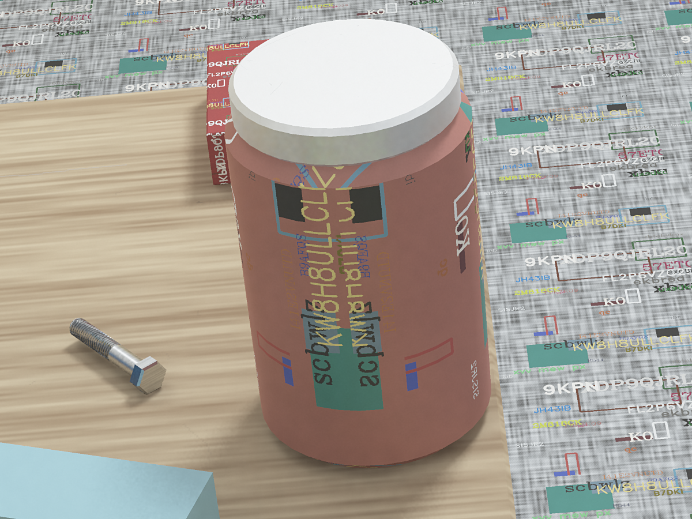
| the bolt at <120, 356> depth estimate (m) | 0.931 |
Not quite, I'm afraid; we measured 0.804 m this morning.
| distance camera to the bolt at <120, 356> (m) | 0.804 |
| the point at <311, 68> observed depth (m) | 0.717 |
